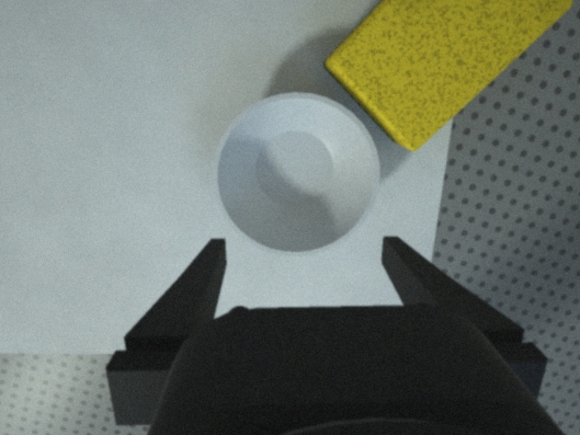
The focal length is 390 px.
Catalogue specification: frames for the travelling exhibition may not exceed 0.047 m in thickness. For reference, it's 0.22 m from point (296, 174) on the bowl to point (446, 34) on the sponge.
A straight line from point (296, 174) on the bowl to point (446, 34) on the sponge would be 0.22 m long.
